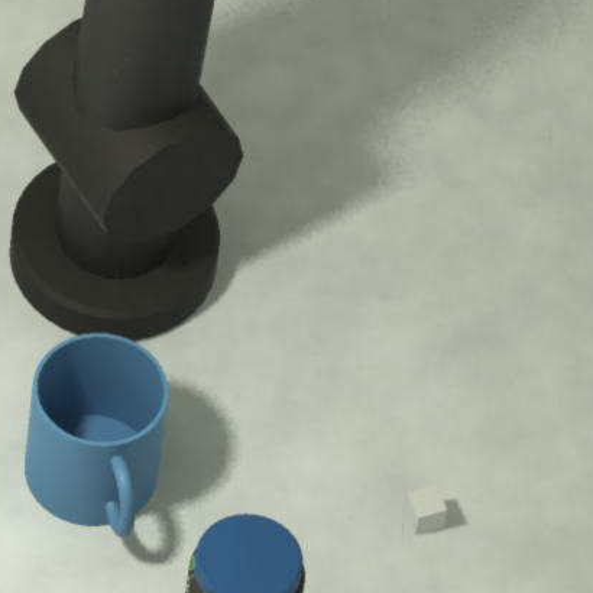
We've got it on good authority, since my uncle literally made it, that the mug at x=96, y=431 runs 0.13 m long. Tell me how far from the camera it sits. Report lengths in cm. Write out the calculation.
Real size ~ 13.0 cm (as stated)
Endpoints: (83, 523), (107, 334)
Size in the image = sqrt((107 - 83)**2 + (523 - 334)**2) = 191 px
Focal length ~ 7940 px
Depth = focal length * real size / size in the image = 7940 * 13.0 / 191 = 540.4 cm
